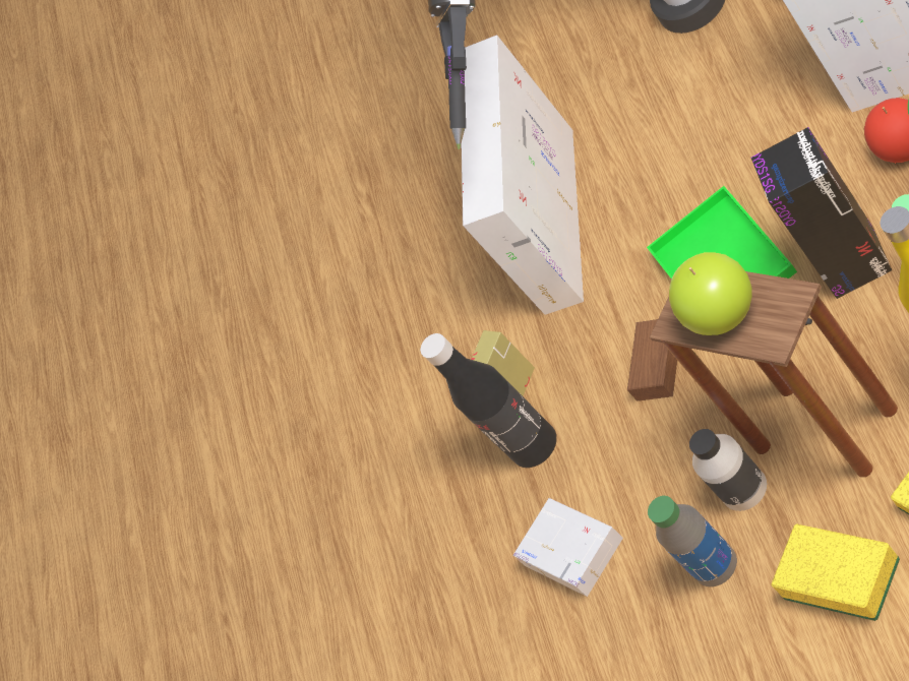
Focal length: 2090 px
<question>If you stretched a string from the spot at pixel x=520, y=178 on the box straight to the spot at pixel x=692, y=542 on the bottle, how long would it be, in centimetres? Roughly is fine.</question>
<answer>I'd say 52 centimetres.</answer>
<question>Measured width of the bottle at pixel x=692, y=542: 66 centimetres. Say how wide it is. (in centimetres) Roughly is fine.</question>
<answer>66 centimetres can't be right. It looks like about 5 centimetres.</answer>
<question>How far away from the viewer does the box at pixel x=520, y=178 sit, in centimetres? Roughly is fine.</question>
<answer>I'd estimate 242 centimetres.</answer>
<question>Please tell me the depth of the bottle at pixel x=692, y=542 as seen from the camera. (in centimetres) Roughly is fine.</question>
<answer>The bottle at pixel x=692, y=542 sits about 213 centimetres away.</answer>
